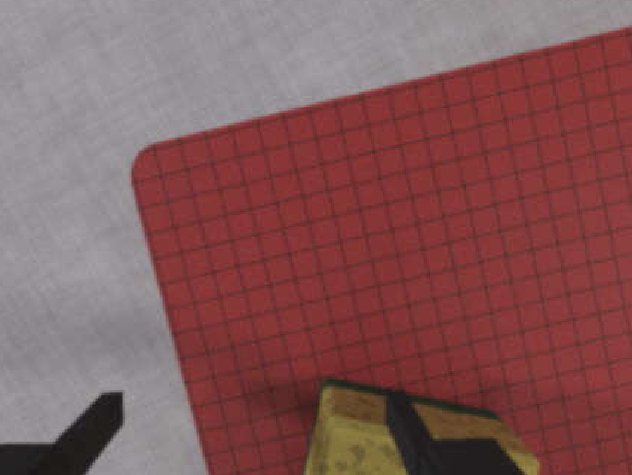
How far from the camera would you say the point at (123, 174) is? about 15 cm
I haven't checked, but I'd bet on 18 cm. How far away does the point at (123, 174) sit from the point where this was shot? about 15 cm
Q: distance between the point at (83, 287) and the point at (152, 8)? about 9 cm
